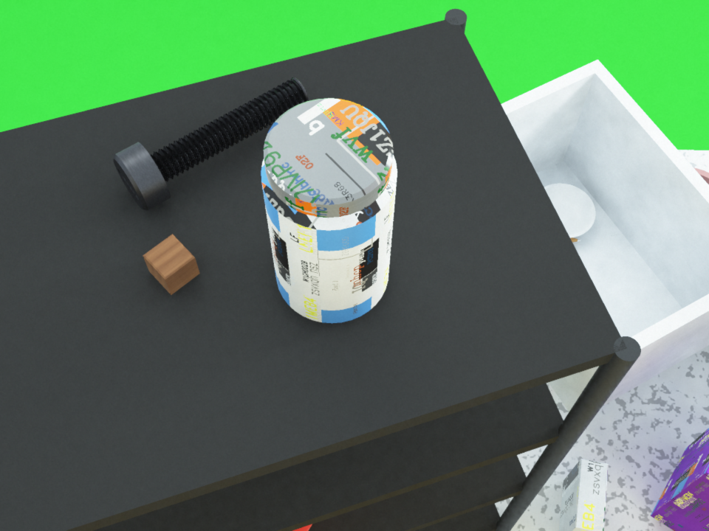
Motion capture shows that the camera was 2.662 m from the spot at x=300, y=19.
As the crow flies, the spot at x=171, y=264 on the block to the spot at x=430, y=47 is 0.269 m.
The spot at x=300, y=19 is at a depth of 2.662 m.
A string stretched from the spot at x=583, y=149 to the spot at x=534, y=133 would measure 0.095 m.
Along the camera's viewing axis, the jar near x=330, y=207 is 0.463 m out.
